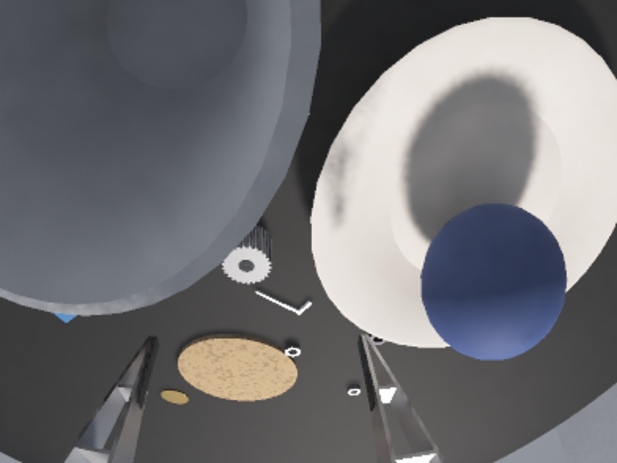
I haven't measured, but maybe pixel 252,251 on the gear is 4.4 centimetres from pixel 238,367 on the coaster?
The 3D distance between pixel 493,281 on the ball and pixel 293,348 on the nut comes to 14.7 centimetres.
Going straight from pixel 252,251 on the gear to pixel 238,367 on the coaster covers 12.4 centimetres.
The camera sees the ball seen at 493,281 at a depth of 11.9 centimetres.
